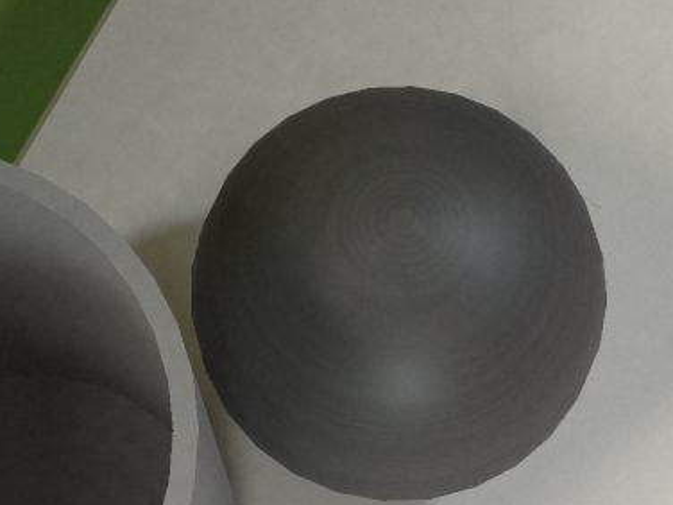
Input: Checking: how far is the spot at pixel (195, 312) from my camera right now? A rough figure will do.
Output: 28 centimetres
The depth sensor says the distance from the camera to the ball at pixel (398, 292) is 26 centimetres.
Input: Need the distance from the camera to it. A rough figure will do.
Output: 26 centimetres
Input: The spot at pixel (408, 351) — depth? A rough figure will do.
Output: 26 centimetres
